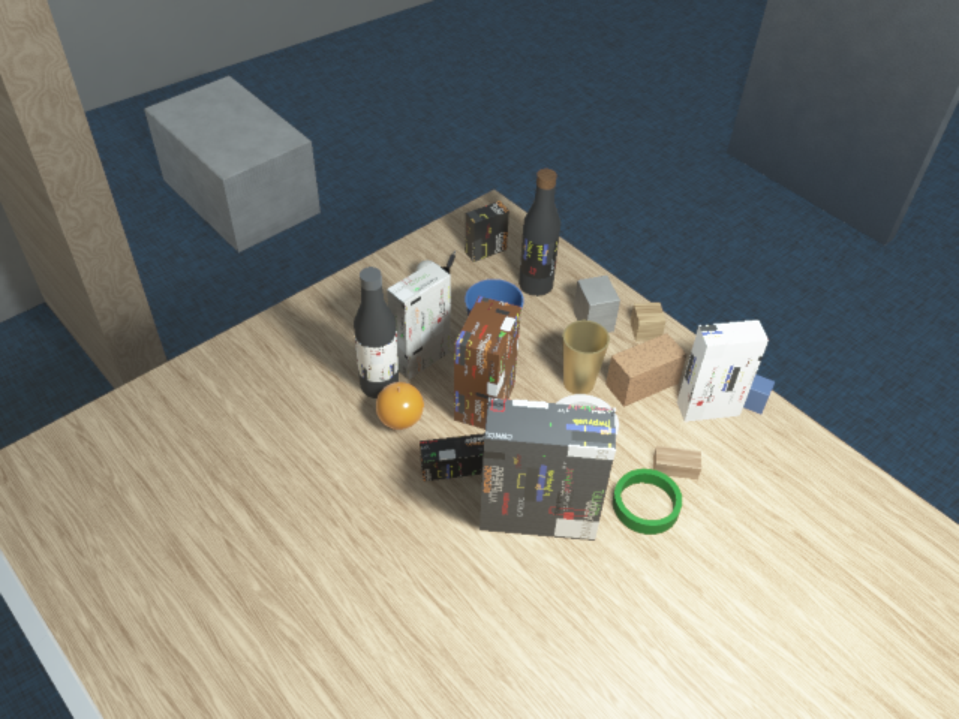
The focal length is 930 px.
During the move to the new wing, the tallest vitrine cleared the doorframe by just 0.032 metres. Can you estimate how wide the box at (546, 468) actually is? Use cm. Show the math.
Distance from the camera ≈ 115.2 cm
Edges: (483, 464), (609, 475)
Size in the image = √((609 - 483)² + (475 - 464)²) = 126 px
Physical size = distance from the camera · size in the image / focal length = 115.2 · 126 / 930 = 15.6 cm
